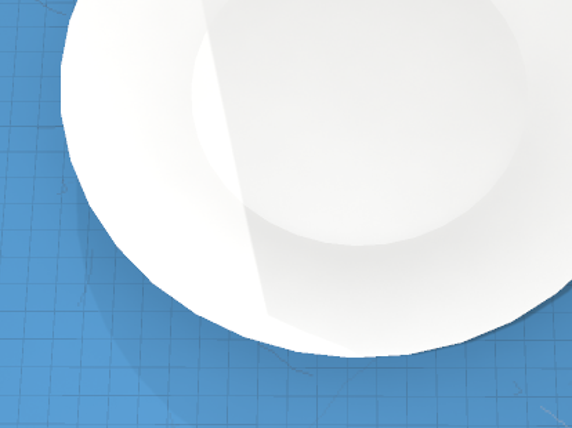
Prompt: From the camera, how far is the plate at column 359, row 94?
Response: 0.707 m

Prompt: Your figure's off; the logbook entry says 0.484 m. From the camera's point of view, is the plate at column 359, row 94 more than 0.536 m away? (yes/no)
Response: no

